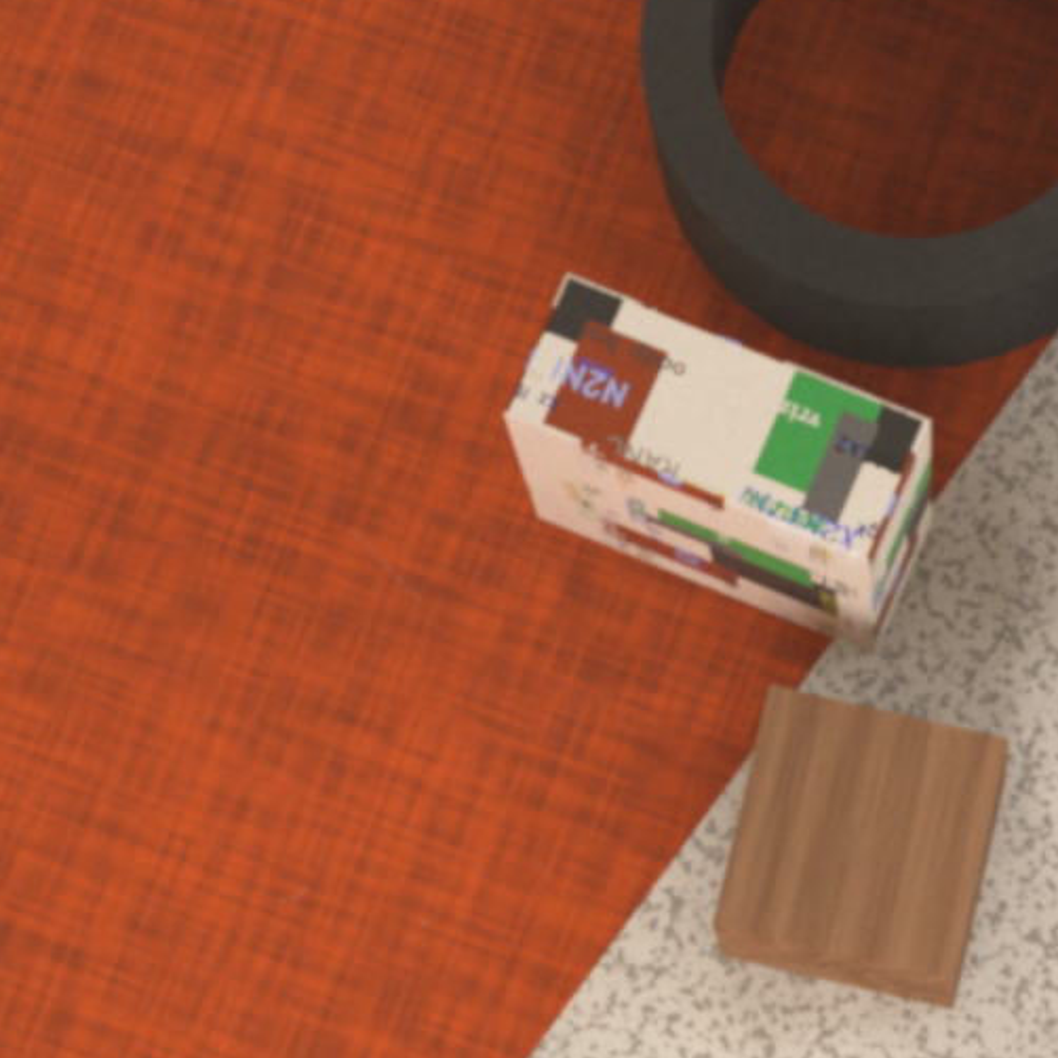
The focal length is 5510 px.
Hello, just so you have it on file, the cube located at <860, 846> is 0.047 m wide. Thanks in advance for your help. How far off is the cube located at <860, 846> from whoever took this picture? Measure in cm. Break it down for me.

True span = 4.7 cm (from the question)
Opposite edges: (738, 818), (983, 874)
Span in pixels = √((983 - 738)² + (874 - 818)²) = 251 px
Depth = focal length × true span / span in pixels = 5510 × 4.7 / 251 = 103.2 cm
